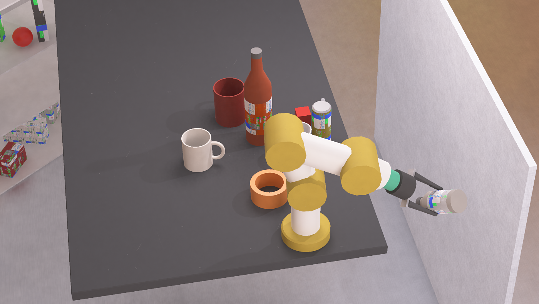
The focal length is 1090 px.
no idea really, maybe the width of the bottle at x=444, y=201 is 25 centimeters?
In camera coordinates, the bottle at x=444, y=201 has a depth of 268 centimeters.
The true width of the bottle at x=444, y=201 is 6 centimeters.
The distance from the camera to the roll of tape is 284 centimeters.
